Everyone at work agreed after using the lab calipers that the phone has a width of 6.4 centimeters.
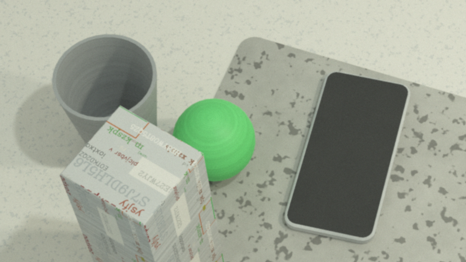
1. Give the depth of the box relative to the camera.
approx. 72.4 centimeters
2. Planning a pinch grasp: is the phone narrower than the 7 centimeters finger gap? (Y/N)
Y
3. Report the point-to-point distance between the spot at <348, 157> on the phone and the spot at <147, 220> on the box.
approx. 23.2 centimeters
